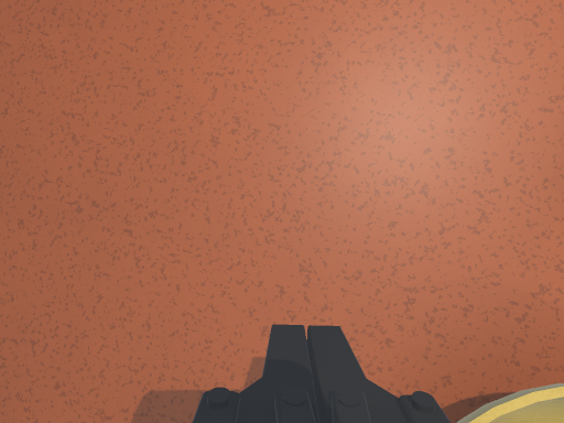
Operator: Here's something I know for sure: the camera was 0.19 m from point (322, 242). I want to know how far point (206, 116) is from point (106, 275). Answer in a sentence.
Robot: I get 0.111 m.
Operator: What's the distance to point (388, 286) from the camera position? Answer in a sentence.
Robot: The depth is 0.183 m.
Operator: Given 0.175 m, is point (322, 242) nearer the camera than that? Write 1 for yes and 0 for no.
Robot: 0
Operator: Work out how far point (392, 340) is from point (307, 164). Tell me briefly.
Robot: 0.103 m
